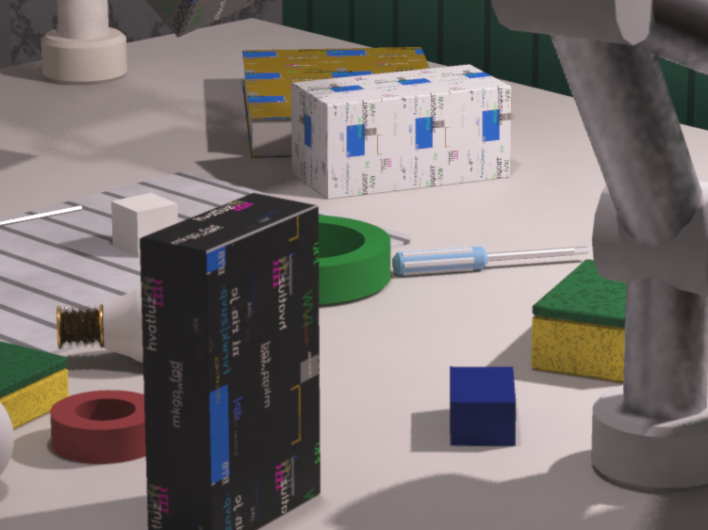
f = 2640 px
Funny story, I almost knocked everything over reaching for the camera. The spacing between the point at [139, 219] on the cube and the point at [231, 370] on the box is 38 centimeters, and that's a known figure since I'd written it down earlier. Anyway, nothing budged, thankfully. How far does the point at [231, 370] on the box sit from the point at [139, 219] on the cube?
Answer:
38 centimeters.
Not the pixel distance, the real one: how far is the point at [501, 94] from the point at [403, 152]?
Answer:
6.9 centimeters.
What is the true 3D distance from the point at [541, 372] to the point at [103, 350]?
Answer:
21.5 centimeters.
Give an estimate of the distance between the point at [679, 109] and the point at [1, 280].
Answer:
54.7 centimeters.
